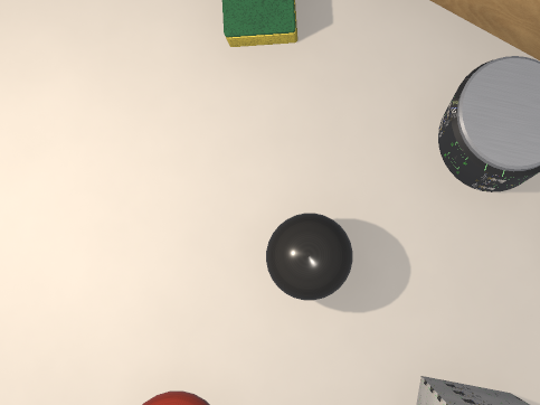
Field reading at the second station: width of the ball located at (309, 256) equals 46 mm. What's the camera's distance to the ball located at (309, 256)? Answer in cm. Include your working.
True span ~ 4.6 cm (from the question)
Endpoints: (266, 256), (351, 256)
Span in the image = 351 - 266 = 85 px
Focal length ~ 960 px
Depth = focal length * true span / span in the image = 960 * 4.6 / 85 = 52.0 cm
